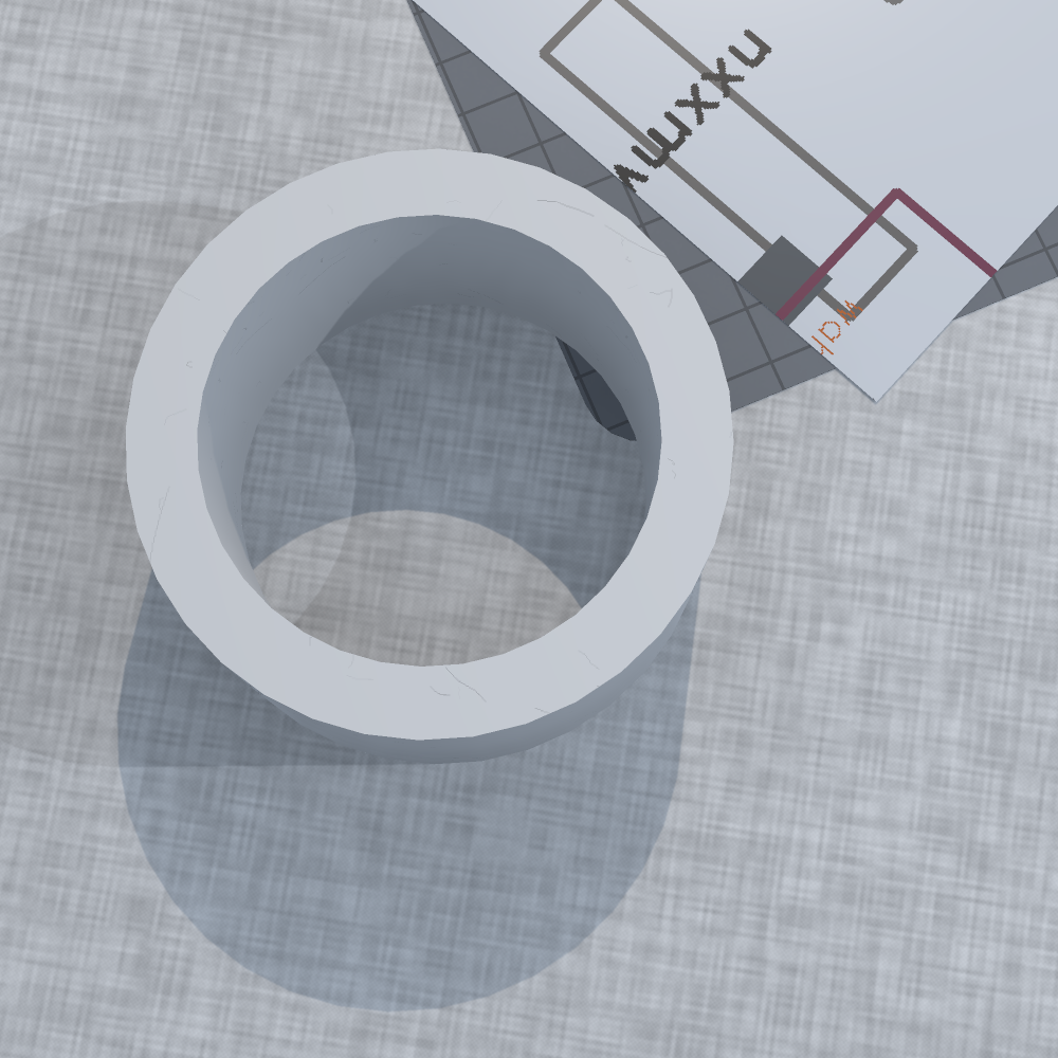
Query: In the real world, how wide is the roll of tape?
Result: 3.9 inches
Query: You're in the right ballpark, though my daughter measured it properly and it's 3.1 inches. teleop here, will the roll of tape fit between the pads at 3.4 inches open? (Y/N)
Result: Y
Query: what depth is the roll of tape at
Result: 11 inches
